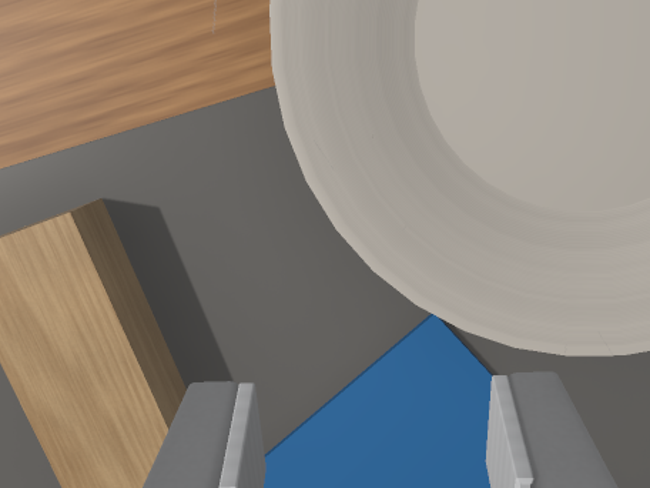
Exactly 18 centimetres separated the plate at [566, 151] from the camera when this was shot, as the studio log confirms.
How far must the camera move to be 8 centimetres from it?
10 centimetres.
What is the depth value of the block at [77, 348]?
Roughly 18.1 centimetres.
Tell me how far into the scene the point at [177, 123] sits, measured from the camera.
Roughly 18.9 centimetres.
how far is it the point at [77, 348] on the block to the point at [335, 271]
Roughly 6.3 centimetres.
